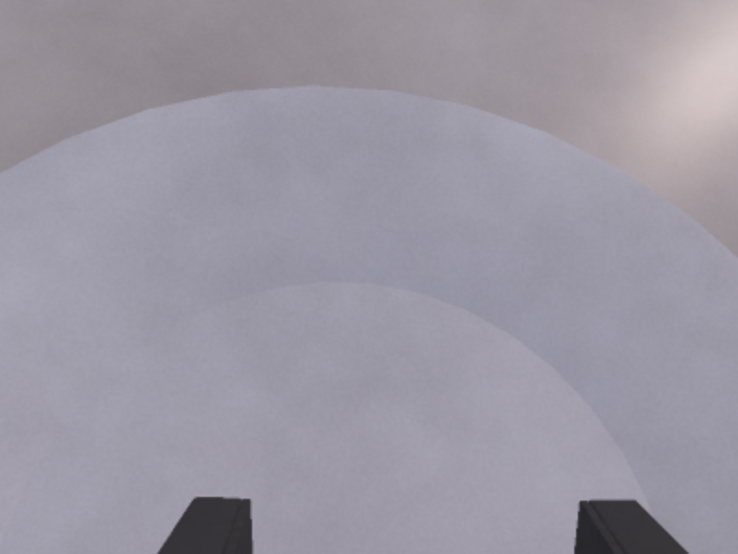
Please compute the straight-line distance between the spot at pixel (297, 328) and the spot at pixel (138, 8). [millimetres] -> Approximately 120 millimetres
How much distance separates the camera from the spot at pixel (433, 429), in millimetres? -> Approximately 136 millimetres
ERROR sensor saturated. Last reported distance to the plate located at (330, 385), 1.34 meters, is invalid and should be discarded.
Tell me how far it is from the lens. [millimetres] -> Approximately 138 millimetres
